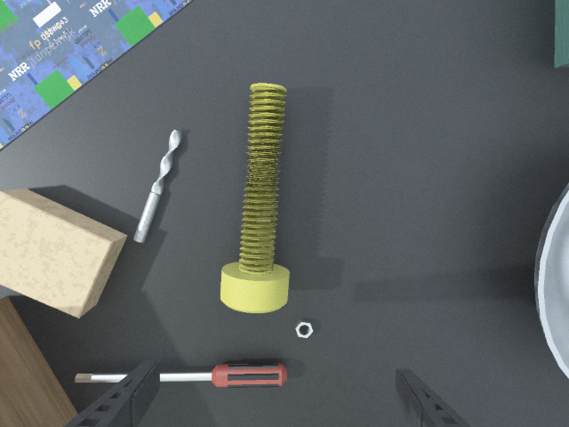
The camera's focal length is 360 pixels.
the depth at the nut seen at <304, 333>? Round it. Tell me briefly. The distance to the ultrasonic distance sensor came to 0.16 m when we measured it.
Somewhere near 0.22 m.
